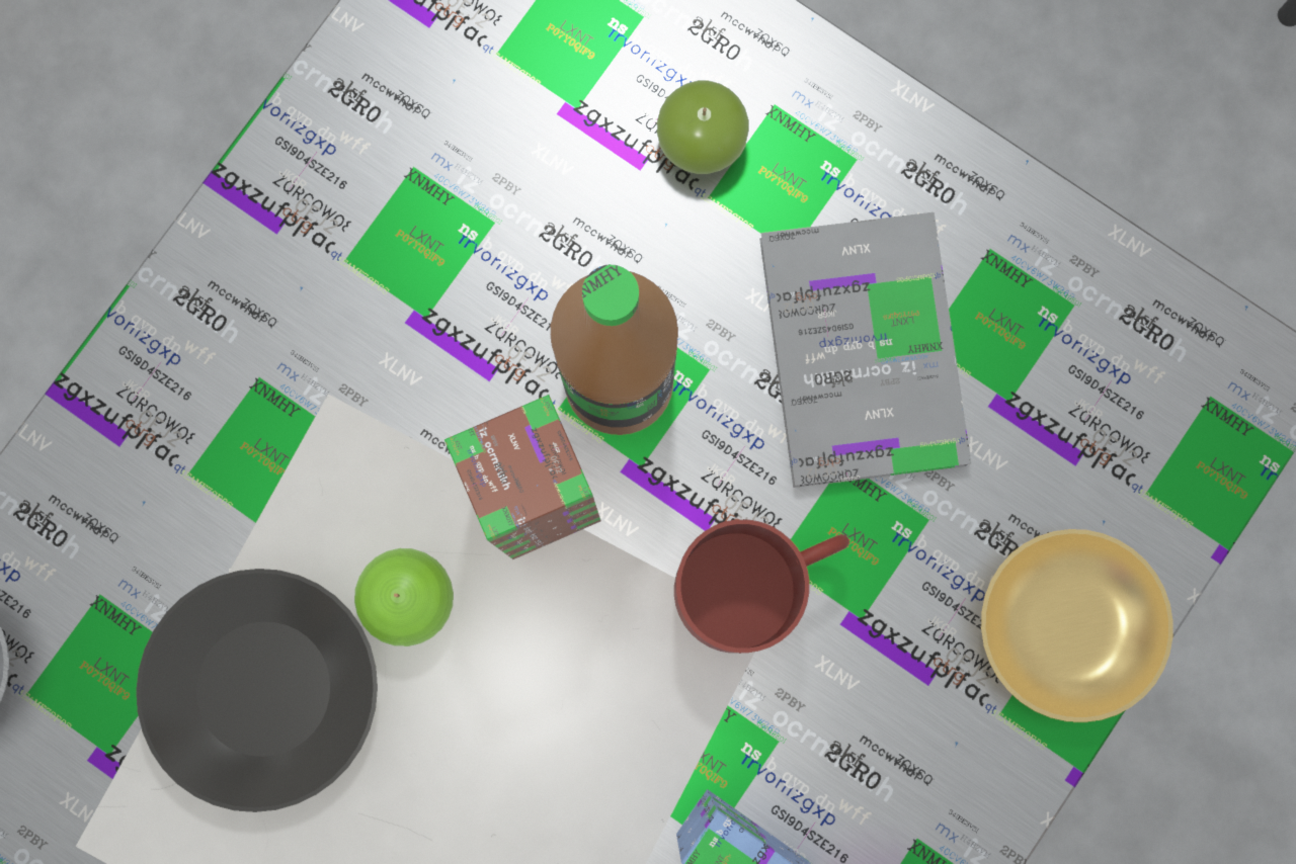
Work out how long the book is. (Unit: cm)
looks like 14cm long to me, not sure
17.7 centimetres.
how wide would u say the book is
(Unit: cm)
12.2 centimetres.
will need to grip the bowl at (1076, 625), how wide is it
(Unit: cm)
12.8 centimetres.
